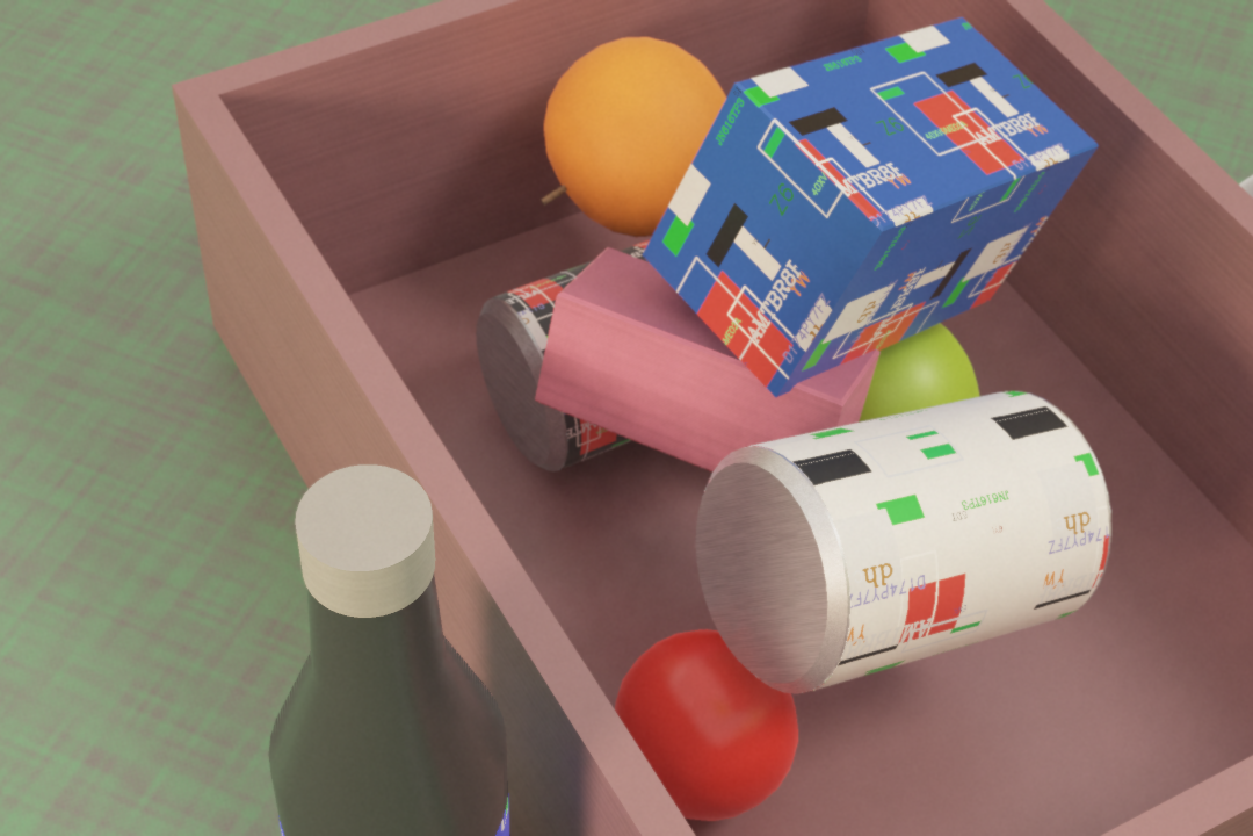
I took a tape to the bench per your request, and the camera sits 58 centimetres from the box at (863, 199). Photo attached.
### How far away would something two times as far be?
116 centimetres.

